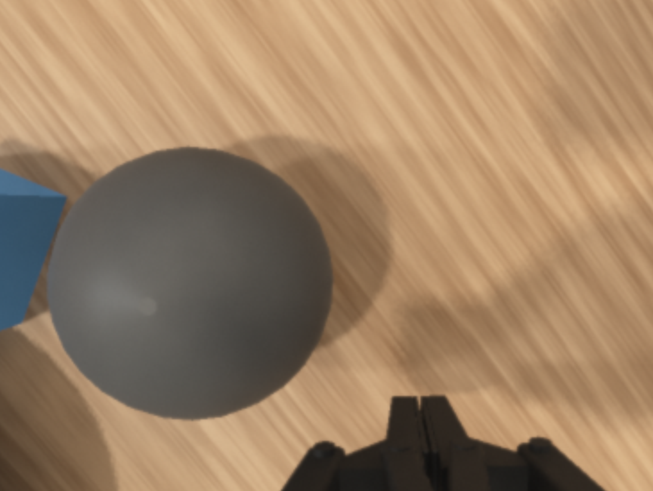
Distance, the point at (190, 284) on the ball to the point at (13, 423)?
My estimate is 4.6 inches.

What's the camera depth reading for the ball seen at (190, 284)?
4.5 inches.

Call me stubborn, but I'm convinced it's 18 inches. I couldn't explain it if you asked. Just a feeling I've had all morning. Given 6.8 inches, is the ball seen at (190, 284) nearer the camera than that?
Yes

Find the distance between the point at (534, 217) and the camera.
About 6.7 inches.

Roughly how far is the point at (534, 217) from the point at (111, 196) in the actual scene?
4.6 inches or so.

